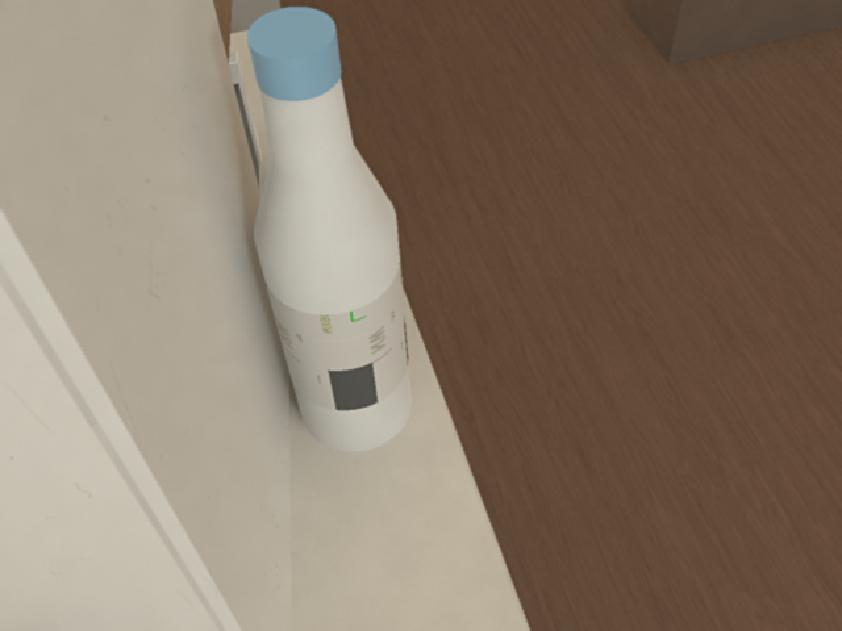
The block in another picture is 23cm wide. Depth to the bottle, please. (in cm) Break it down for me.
True size ≈ 5.7 cm
Edge pixels: (257, 246), (394, 212)
Apparent size = √((394 - 257)² + (246 - 212)²) = 141 px
Focal length ≈ 900 px
Distance from the camera = focal length × true size / apparent size = 900 × 5.7 / 141 = 36.4 cm
